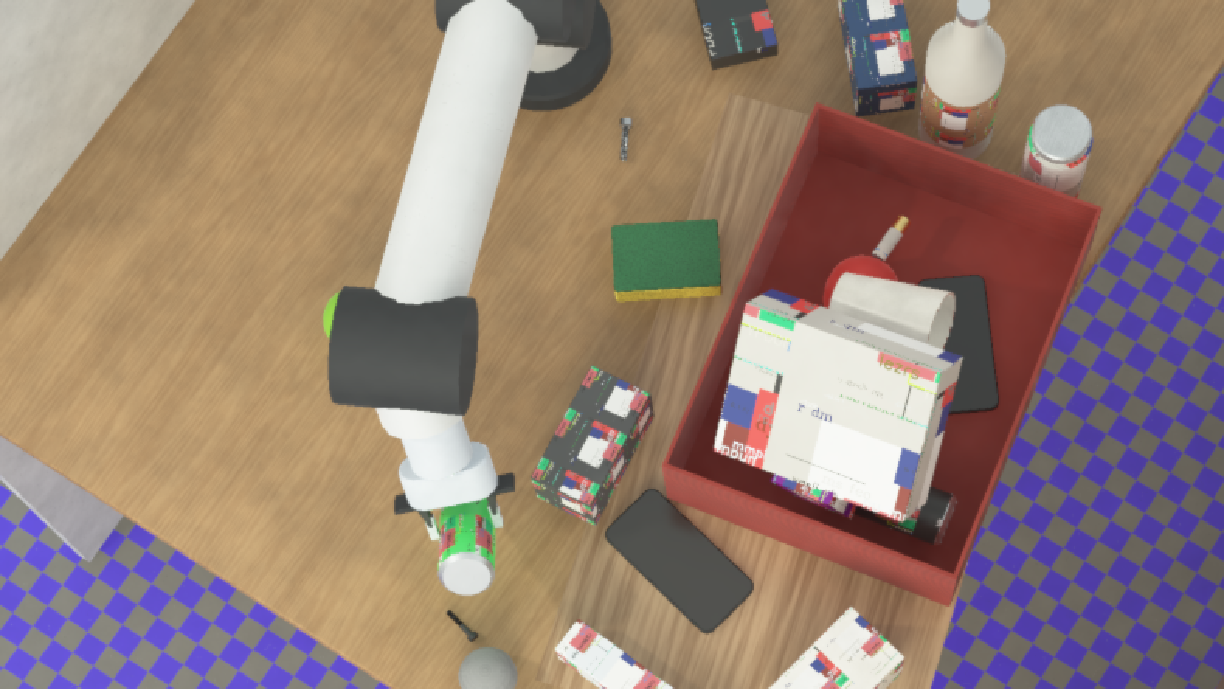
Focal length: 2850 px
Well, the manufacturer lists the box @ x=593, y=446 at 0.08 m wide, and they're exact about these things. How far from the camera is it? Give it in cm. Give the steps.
Physical span = 8.0 cm (given)
Edges: (559, 427), (627, 463)
Span in the image = sqrt((627 - 559)^2 + (463 - 427)^2) = 77 px
Depth = focal length * physical span / span in the image = 2850 * 8.0 / 77 = 296.1 cm
